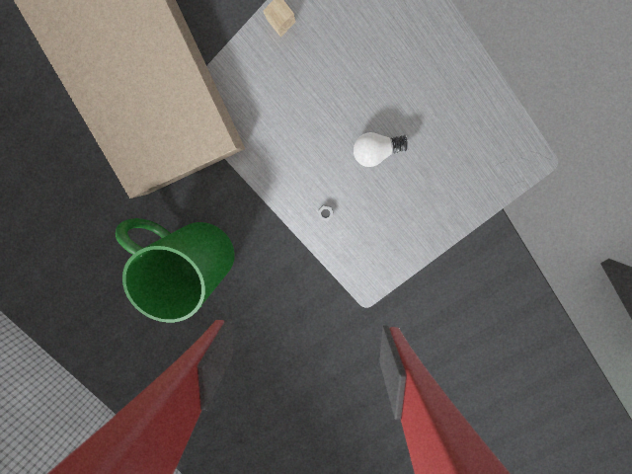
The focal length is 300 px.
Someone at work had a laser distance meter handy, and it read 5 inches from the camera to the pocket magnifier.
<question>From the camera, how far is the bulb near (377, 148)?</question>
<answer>11.7 inches</answer>
